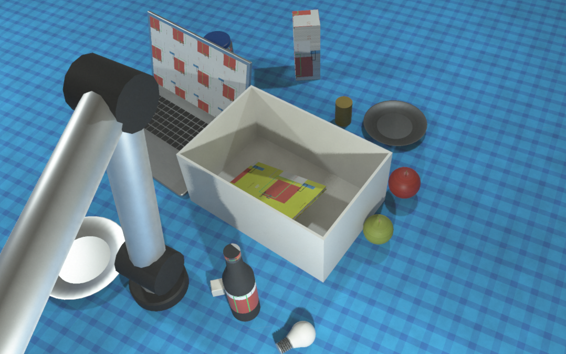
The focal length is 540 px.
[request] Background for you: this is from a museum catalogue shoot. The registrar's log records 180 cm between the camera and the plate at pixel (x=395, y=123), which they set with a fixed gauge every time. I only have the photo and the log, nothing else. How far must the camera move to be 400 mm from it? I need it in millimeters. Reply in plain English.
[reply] Going by the figure you gave, it's 1400 mm.
